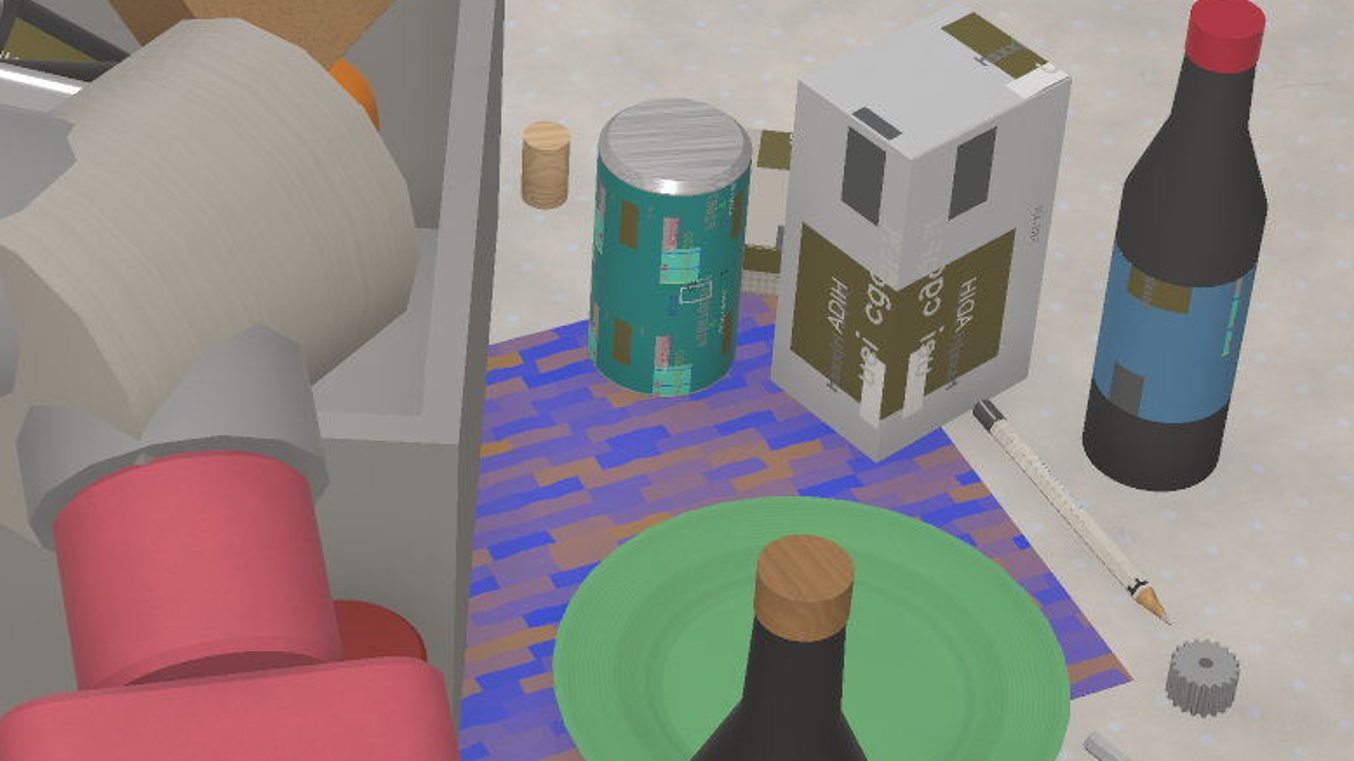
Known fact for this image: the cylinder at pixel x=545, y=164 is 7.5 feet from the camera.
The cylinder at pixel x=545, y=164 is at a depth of 7.5 feet.
